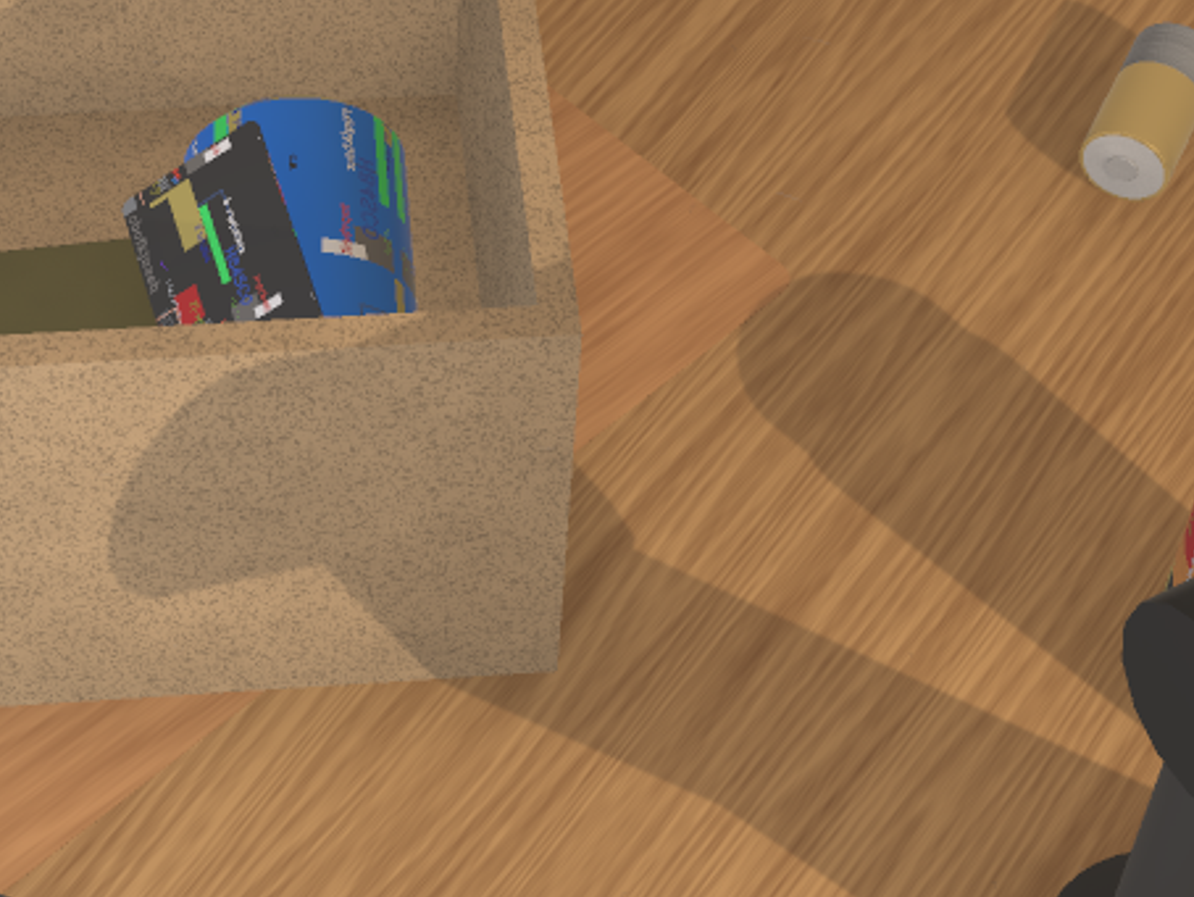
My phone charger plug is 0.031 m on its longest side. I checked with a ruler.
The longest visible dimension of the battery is 0.069 m.
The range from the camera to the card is 0.956 m.
